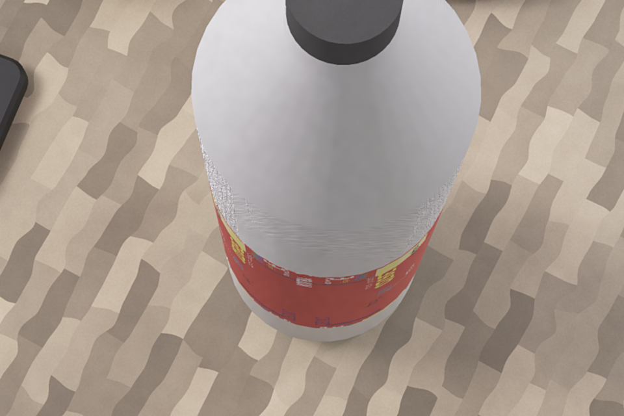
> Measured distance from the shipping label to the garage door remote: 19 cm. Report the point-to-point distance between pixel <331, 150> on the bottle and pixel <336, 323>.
21 cm
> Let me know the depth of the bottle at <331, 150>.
39.9 cm
